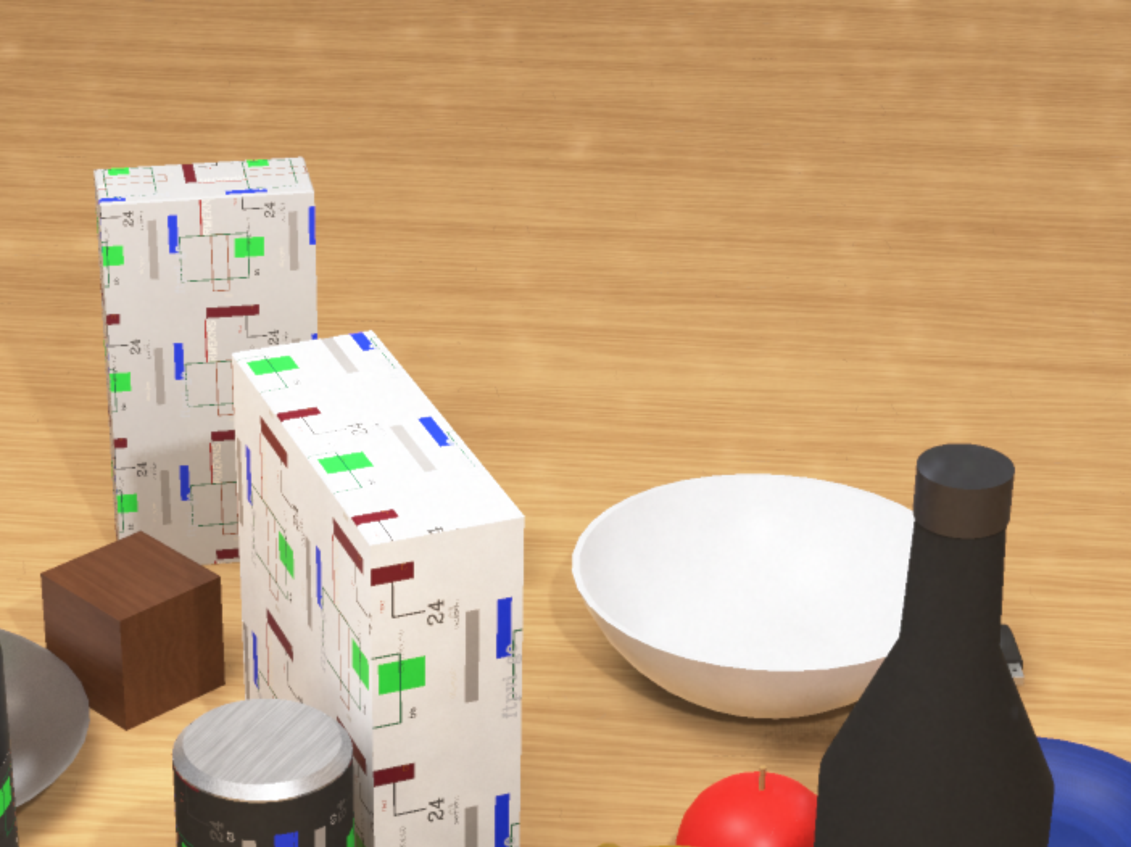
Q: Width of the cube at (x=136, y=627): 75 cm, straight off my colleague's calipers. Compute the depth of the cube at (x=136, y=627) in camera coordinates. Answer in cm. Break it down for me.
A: 75 cm can't be right, so I'll go by the picture.
True size ≈ 7.5 cm
Endpoints: (64, 660), (219, 594)
Apparent size = sqrt((219 - 64)^2 + (660 - 594)^2) = 168 px
Focal length ≈ 3270 px
Distance = focal length * true size / apparent size = 3270 * 7.5 / 168 = 146.0 cm
